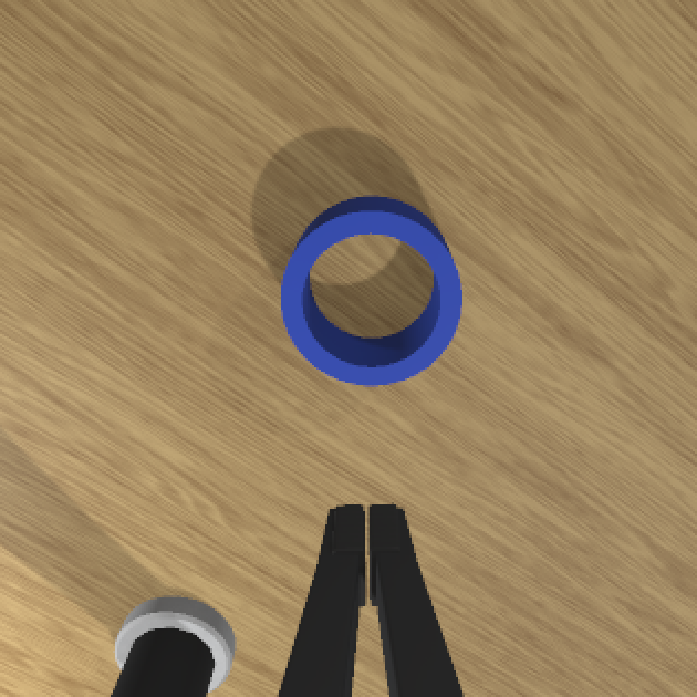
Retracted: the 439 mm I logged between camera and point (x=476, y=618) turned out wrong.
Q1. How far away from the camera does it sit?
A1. Approximately 517 mm.

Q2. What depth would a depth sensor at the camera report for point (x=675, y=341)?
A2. Approximately 430 mm.

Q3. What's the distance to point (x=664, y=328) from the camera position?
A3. Approximately 427 mm.

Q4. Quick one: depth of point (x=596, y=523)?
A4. Approximately 481 mm.

